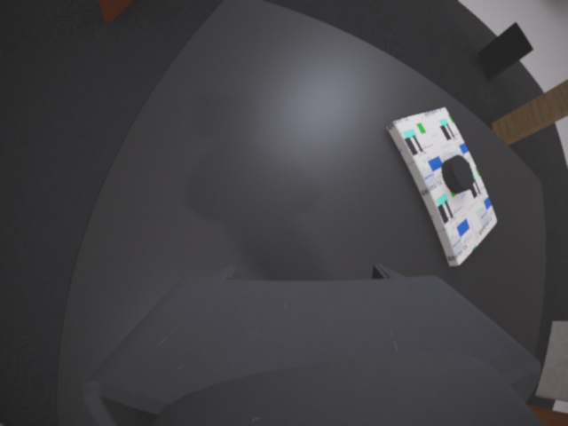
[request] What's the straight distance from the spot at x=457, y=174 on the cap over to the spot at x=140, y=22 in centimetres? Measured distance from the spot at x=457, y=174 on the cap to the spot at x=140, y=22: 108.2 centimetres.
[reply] 108.2
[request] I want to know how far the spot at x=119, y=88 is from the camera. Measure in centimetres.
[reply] 61
